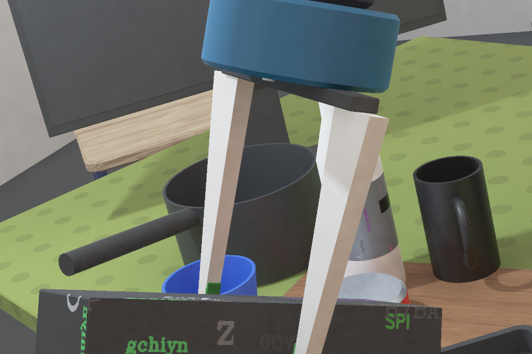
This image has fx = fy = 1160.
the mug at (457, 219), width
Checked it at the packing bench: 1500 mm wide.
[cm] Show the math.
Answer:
1500 mm can't be right, so I'll go by the picture.
Distance ≈ 109.0 cm
Opposite edges: (423, 226), (491, 212)
Span in pixels = √((491 − 423)² + (226 − 212)²) = 69 px
Physical span = distance × span in pixels / focal length = 109.0 × 69 / 1160 = 6.5 cm
